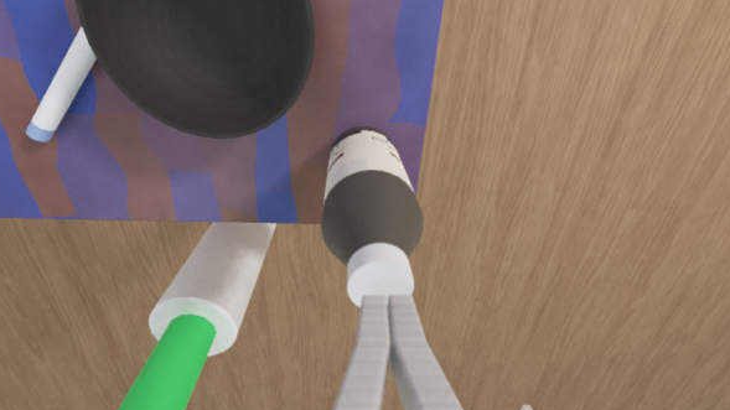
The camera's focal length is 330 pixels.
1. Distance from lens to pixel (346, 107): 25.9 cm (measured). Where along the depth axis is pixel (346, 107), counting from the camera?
25.9 cm.
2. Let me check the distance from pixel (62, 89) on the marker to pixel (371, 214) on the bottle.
24.1 cm.
